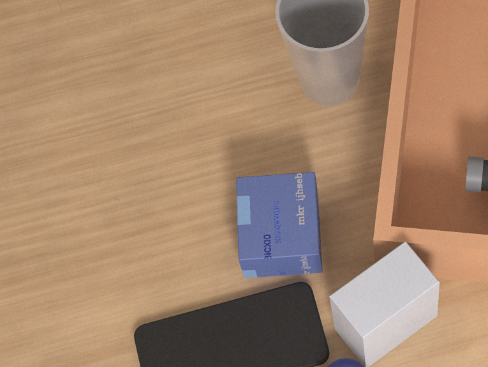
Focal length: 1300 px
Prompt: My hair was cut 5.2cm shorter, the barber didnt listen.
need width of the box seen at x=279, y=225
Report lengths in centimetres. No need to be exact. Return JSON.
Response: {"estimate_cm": 7}

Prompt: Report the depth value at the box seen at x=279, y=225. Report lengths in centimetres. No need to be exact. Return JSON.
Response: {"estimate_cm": 106}

